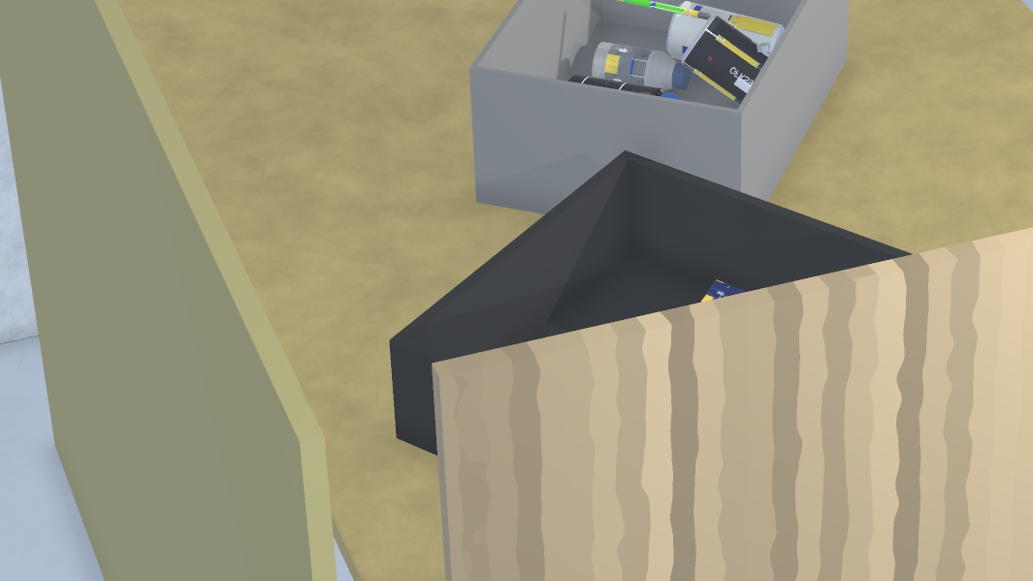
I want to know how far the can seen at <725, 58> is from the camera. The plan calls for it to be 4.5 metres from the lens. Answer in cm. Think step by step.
Real size: about 8.0 cm
Endpoints: (695, 36), (754, 78)
Size in the image = sqrt((754 - 695)^2 + (78 - 36)^2) = 72 px
Focal length: about 3420 px
Distance from the camera = focal length * real size / size in the image = 3420 * 8.0 / 72 = 380.0 cm
